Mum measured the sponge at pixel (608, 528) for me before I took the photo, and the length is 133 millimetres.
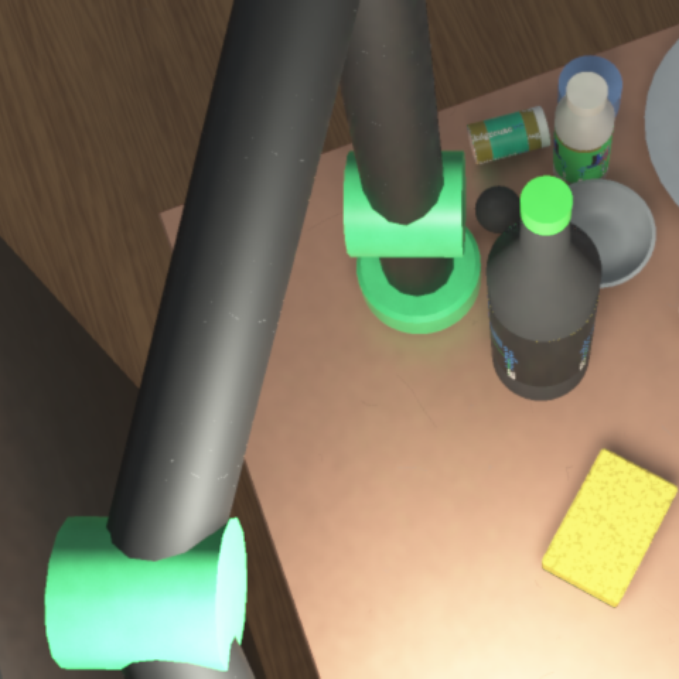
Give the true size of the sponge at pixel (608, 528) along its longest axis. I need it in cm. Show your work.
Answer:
Real size: about 13.3 cm (from the question)
So the length is 13.3 cm.
